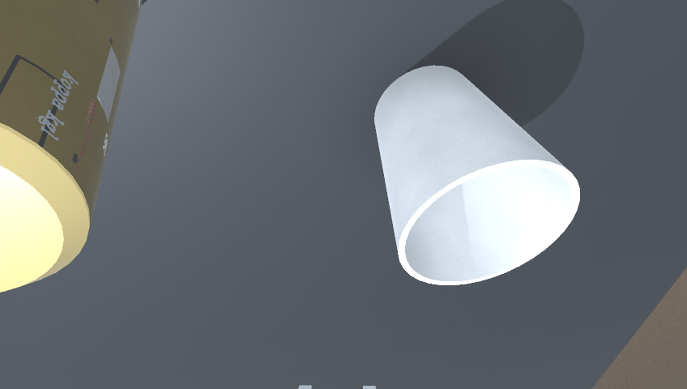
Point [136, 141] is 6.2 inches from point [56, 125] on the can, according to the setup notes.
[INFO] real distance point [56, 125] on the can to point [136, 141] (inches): 6.2
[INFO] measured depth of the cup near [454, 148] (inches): 7.3
